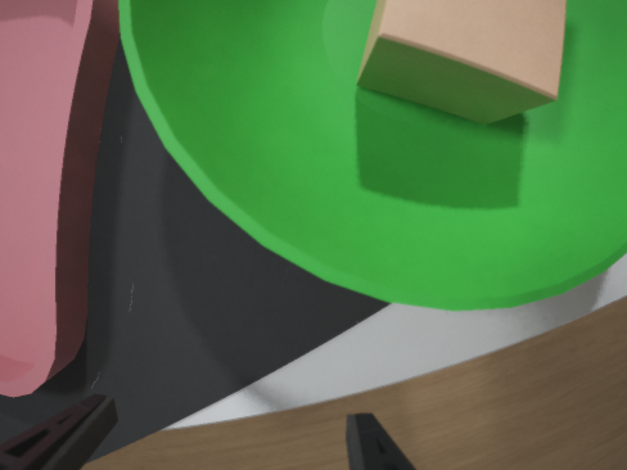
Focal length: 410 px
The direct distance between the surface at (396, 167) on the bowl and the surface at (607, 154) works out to 76 mm.
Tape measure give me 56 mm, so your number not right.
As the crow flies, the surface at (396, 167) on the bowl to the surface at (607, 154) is 56 mm.
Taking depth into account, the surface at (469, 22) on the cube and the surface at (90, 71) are 95 mm apart.
